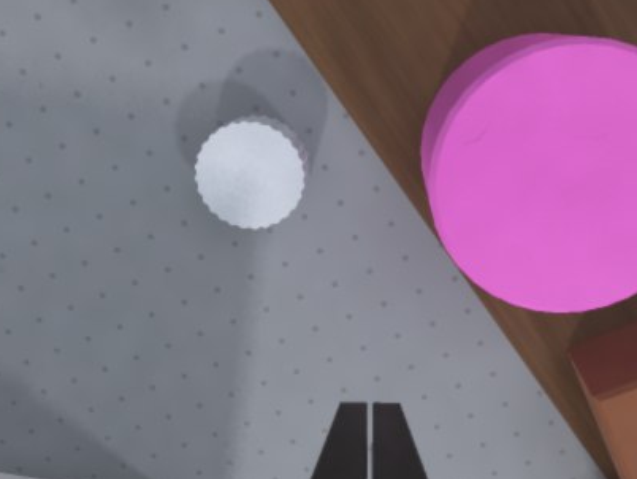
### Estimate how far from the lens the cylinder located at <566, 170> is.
~5.1 inches.

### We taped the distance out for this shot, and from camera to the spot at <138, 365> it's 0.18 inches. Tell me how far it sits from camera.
I think there's been a mix-up: it looks like 7.8 inches, not 0.18 inches.

